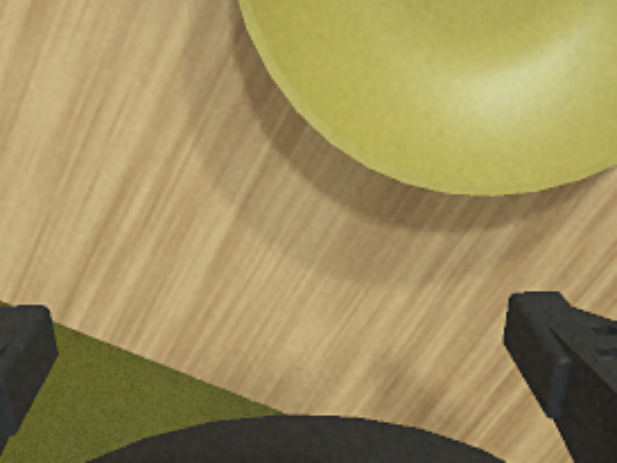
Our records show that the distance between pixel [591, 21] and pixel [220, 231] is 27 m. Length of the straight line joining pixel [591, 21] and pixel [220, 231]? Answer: 27 m can't be right. It looks like about 0.141 m.
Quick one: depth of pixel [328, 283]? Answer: Approx. 0.224 m.
